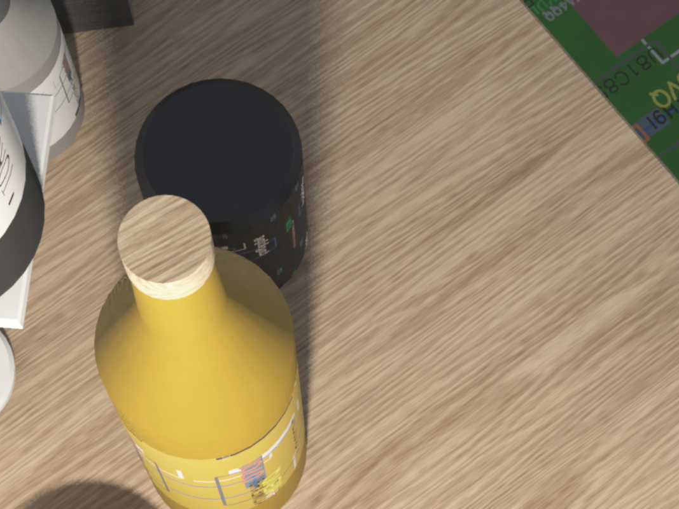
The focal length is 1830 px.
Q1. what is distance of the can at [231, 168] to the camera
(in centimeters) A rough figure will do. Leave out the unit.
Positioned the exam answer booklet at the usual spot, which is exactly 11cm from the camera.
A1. 80

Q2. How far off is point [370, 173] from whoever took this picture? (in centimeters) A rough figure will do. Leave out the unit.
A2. 91

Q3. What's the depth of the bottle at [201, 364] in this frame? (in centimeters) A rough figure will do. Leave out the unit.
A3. 65

